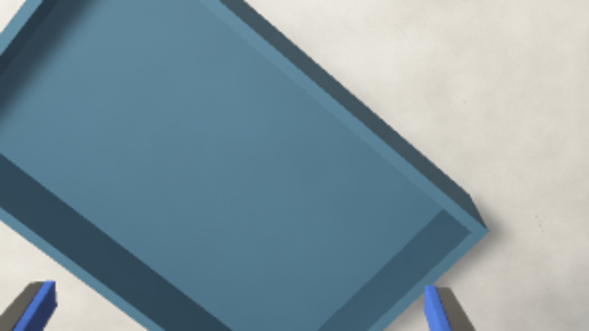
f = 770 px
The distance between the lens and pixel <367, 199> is 47 centimeters.
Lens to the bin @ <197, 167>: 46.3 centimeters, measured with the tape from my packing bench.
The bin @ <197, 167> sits 46.3 centimeters from the camera.
